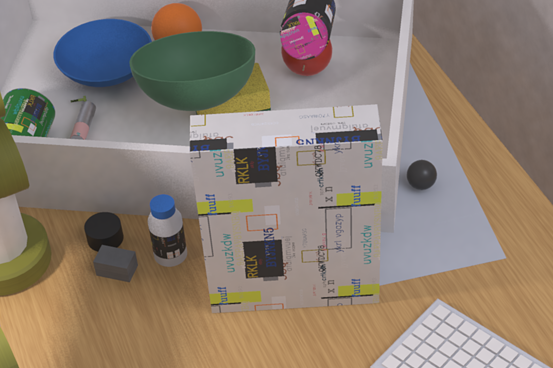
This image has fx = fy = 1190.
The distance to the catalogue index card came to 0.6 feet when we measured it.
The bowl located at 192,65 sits 5.5 feet from the camera.
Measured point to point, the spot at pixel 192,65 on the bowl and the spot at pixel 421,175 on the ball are 1.2 feet apart.
